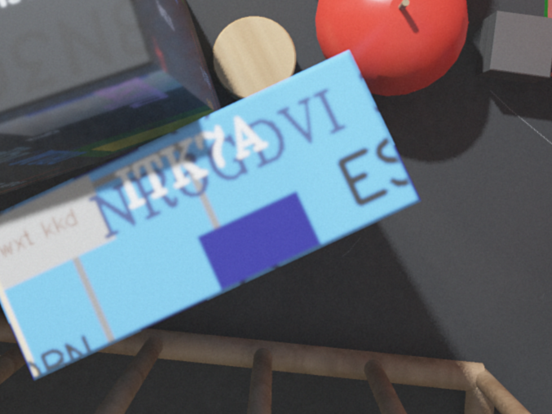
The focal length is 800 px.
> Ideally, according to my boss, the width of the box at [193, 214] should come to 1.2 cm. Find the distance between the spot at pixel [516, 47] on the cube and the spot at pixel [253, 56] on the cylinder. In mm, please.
~108 mm
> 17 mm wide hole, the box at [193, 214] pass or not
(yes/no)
no
